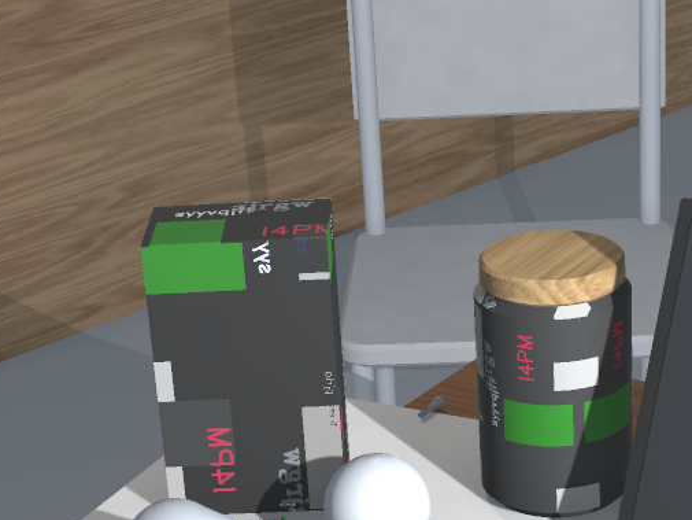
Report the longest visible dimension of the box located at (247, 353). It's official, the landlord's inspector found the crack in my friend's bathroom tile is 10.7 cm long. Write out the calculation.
Distance ~ 113.2 cm
Opposite edges: (234, 204), (256, 512)
Apparent span = sqrt((256 - 234)**2 + (512 - 204)**2) = 309 px
Focal length ~ 2050 px
True span = distance * apparent span / focal length = 113.2 * 309 / 2050 = 17.1 cm
